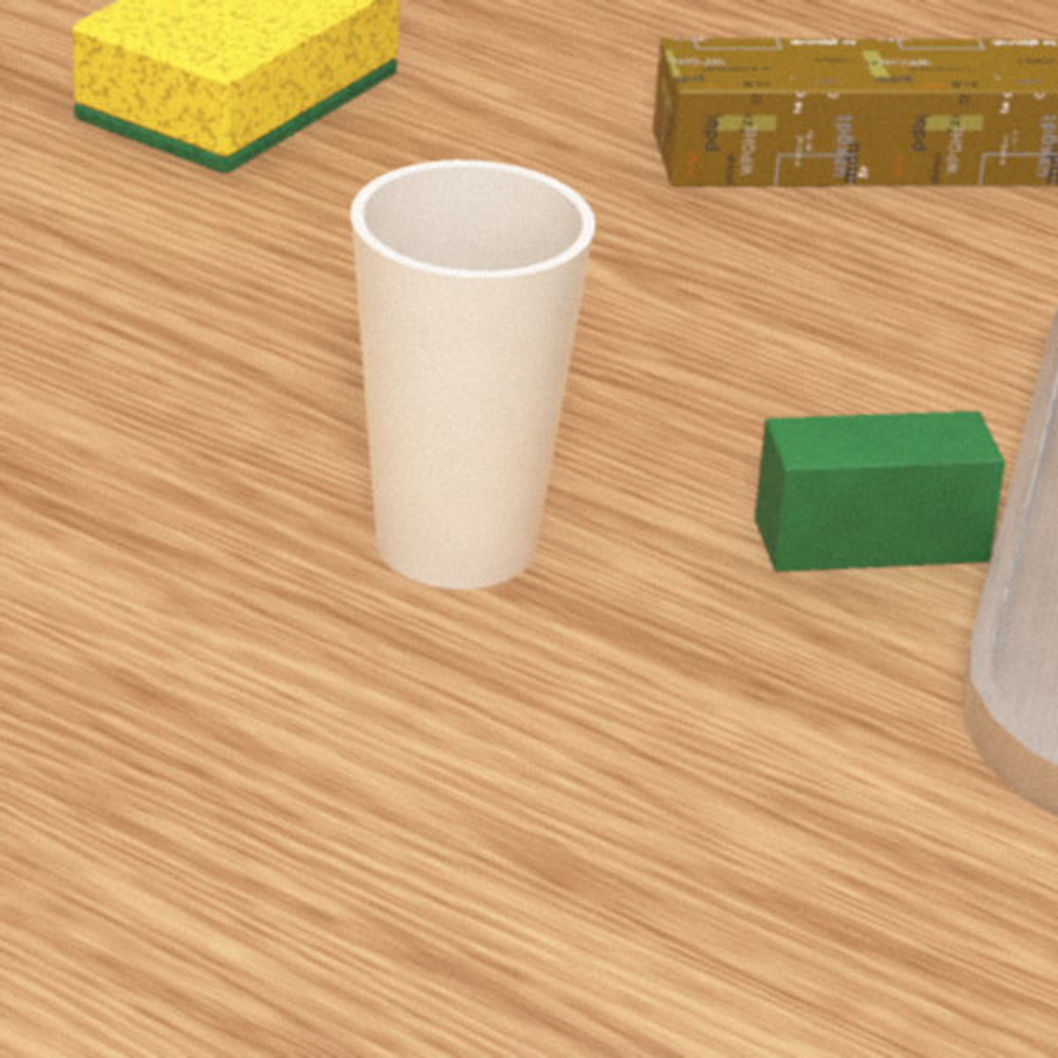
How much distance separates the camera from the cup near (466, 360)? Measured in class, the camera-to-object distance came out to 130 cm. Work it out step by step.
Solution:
Distance from the camera = 130.0 cm (from the question)
No estimate is needed, so the answer is 130.0 cm.
